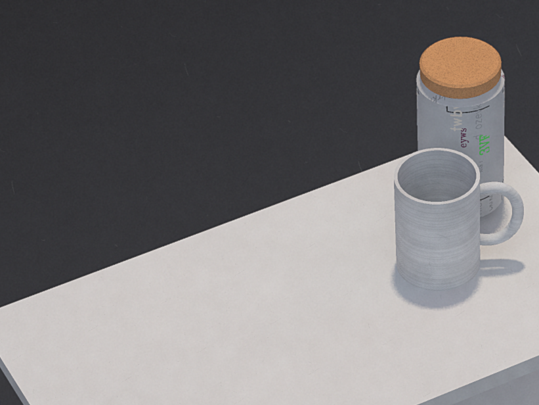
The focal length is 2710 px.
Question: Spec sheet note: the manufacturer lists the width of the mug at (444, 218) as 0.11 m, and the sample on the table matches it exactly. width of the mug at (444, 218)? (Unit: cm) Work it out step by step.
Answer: Actual size ≈ 11.0 cm (from the question)
So the width is 11.0 cm.
